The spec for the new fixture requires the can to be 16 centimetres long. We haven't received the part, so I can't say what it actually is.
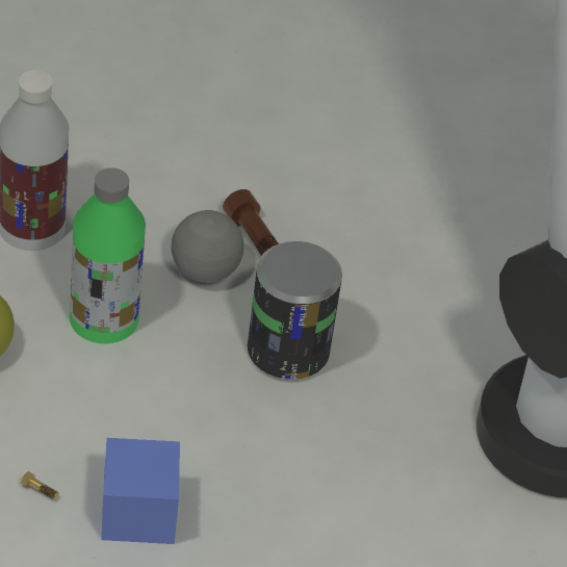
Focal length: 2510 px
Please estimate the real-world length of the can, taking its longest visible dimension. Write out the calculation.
Distance from the camera ≈ 221.4 cm
Edge pixels: (283, 379), (304, 241)
Apparent size = sqrt((304 - 283)^2 + (379 - 241)^2) = 140 px
True size = distance from the camera * apparent size / focal length = 221.4 * 140 / 2510 = 12.3 cm
